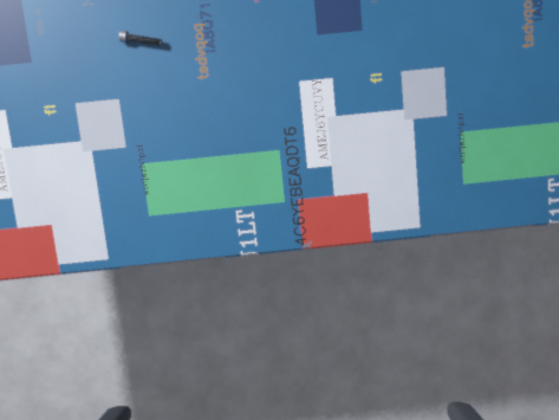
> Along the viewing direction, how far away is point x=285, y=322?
107.9 centimetres.
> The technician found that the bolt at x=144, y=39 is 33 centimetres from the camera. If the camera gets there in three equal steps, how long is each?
11 centimetres.
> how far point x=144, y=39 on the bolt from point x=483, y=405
112.3 centimetres.
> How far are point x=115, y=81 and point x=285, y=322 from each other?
82.9 centimetres.
